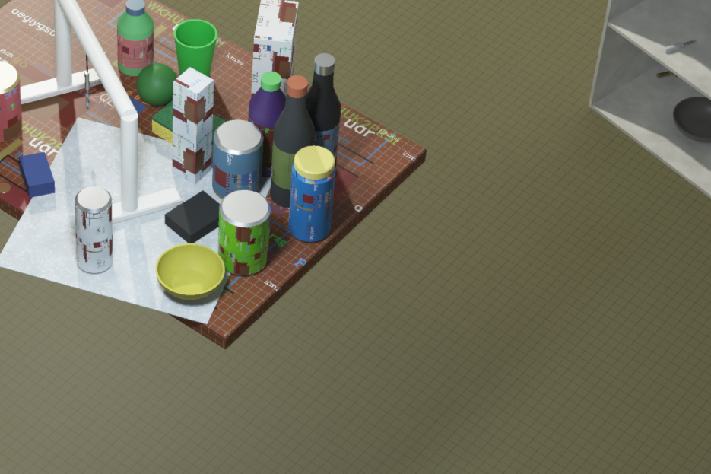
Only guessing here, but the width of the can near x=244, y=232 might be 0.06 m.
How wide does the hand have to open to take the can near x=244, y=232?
roughly 0.07 m

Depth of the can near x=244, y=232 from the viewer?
roughly 3.26 m

